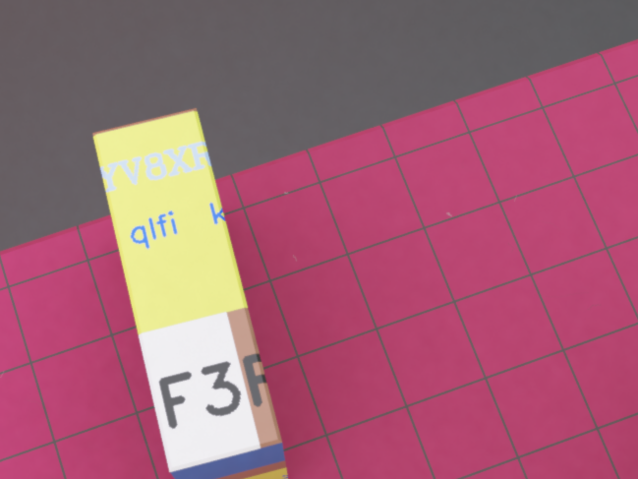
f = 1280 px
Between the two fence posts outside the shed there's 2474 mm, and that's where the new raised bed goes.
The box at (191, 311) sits 305 mm from the camera.
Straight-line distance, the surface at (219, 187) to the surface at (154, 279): 87 mm.
